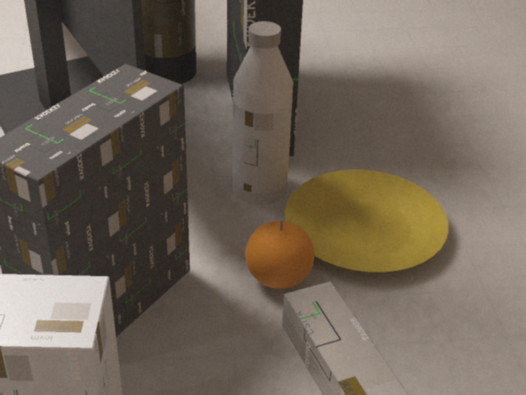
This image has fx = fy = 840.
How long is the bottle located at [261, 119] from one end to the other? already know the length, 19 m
That 19 m doesn't fit this picture. I'd estimate 19.1 centimeters.

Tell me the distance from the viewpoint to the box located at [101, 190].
62.8 centimeters or so.

